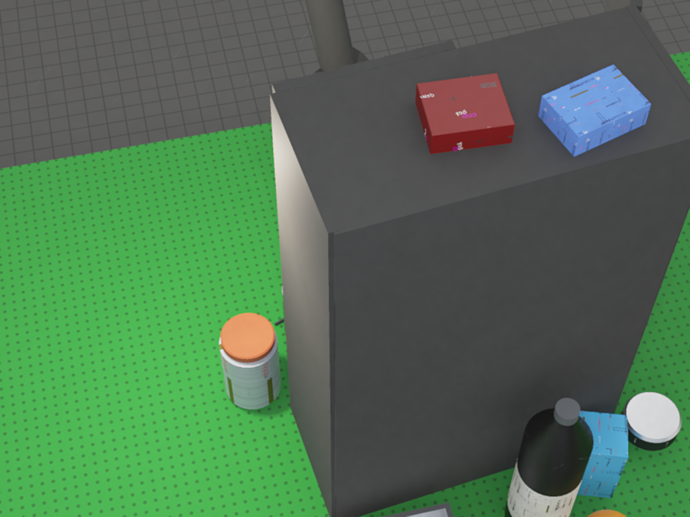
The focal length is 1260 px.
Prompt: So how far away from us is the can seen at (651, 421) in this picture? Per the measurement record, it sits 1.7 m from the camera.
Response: The camera sees the can seen at (651, 421) at a depth of 1.7 m.

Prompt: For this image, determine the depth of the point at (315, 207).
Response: The point at (315, 207) sits 1.16 m from the camera.

